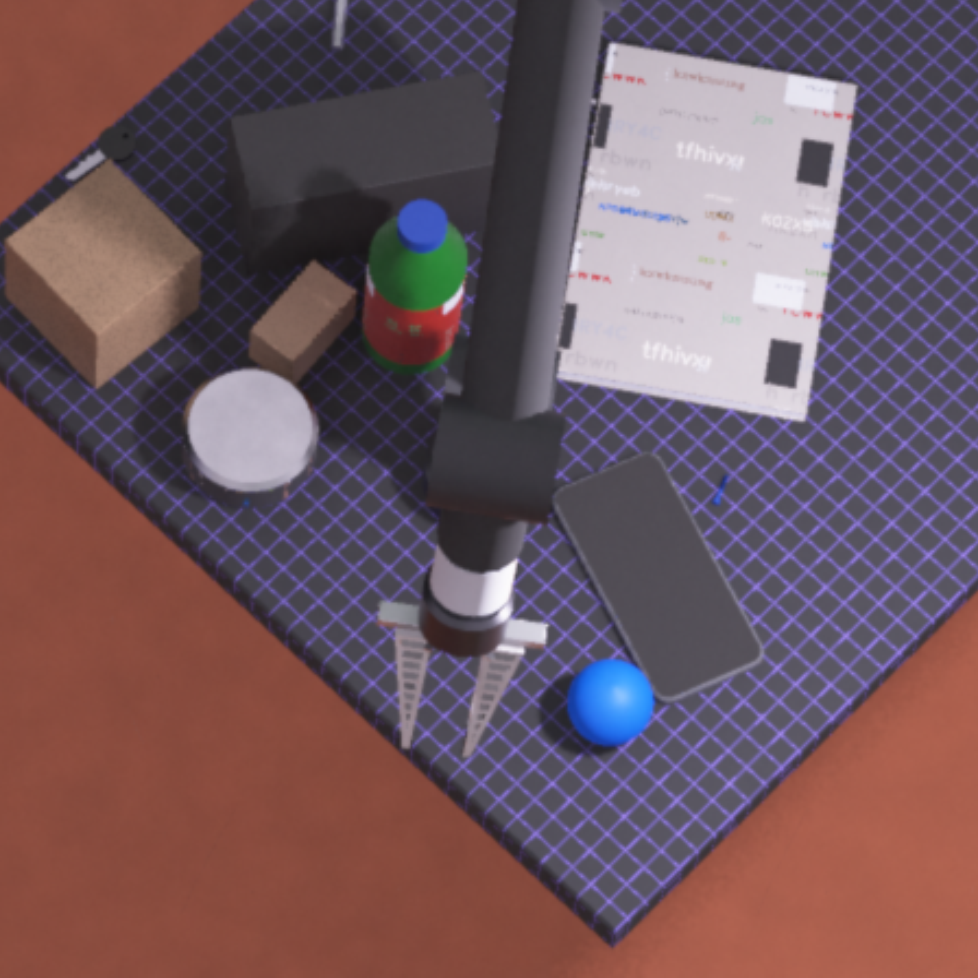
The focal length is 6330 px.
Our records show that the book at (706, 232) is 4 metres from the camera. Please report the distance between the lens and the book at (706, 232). 4 metres
